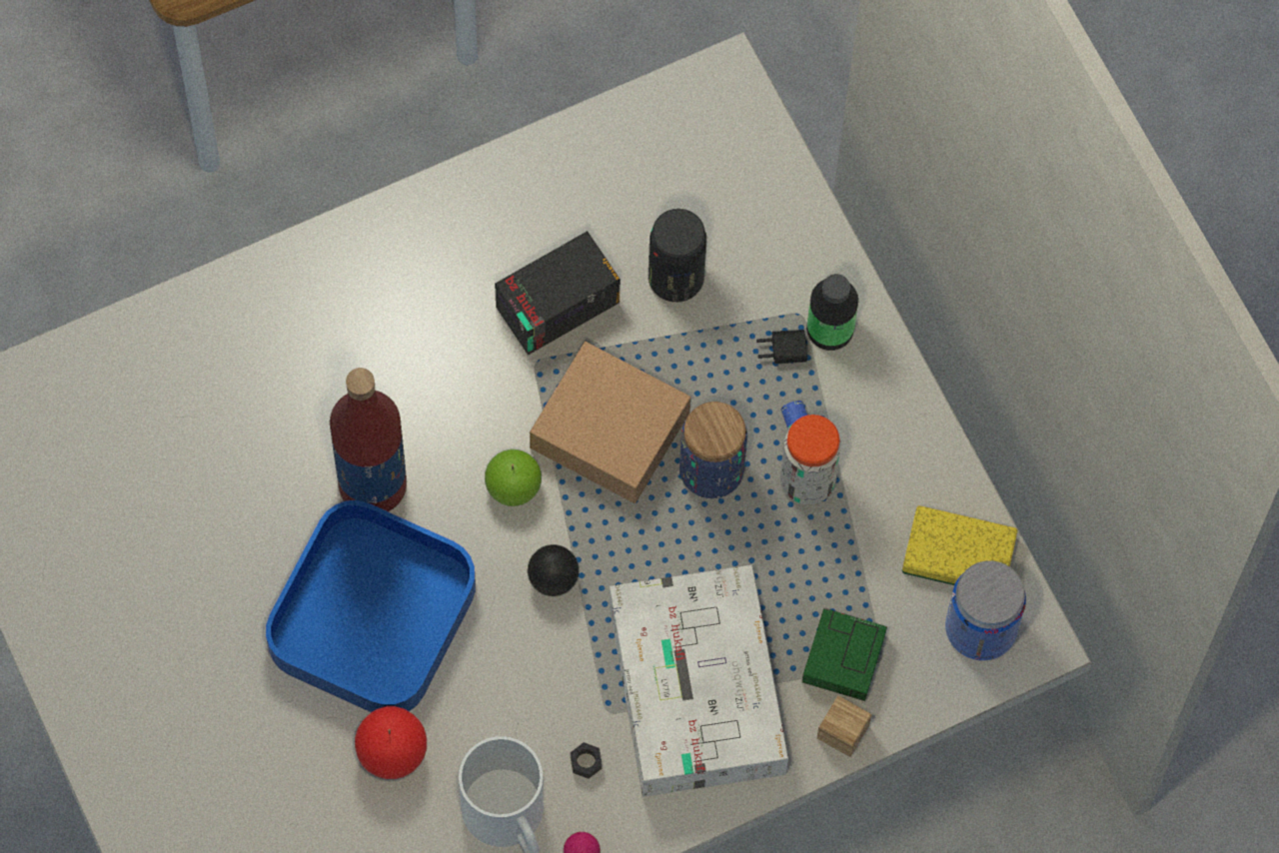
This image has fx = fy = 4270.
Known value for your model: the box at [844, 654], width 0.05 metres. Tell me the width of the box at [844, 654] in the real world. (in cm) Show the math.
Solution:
Physical size = 5.0 cm (from the question)
So the width is 5.0 cm.
